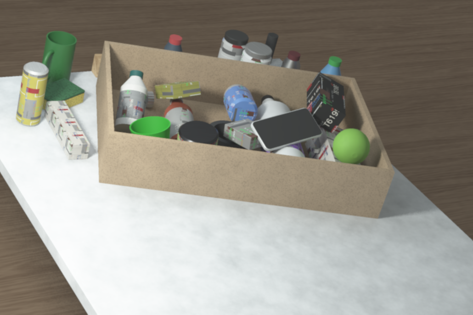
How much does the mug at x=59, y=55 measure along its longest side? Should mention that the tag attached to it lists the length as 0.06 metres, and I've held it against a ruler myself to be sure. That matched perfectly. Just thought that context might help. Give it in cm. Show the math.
True span ≈ 6.0 cm (from the question)
No estimate is needed, so the answer is 6.0 cm.
